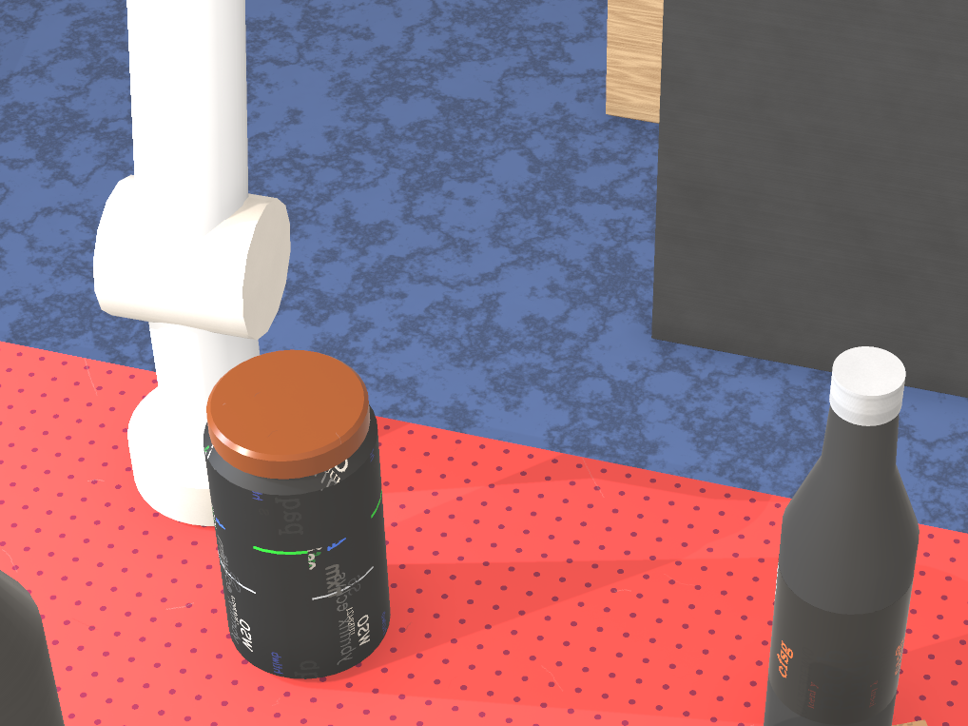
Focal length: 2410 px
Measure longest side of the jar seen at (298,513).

The span of the jar seen at (298,513) along its longest direction is 163 mm.

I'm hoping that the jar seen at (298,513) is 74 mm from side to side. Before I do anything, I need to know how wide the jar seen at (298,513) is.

The width across the jar seen at (298,513) works out to 77 mm.

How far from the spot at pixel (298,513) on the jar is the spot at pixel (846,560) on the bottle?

As the crow flies, the spot at pixel (846,560) on the bottle to the spot at pixel (298,513) on the jar is 247 mm.

